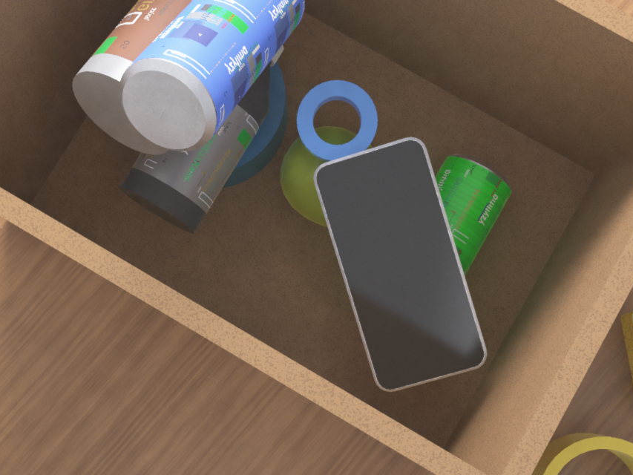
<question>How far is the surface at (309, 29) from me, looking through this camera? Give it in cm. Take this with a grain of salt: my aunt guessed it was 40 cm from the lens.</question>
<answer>73.2</answer>
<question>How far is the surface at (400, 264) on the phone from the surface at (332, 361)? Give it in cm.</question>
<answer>11.6</answer>
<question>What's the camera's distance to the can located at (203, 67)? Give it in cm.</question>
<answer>45.9</answer>
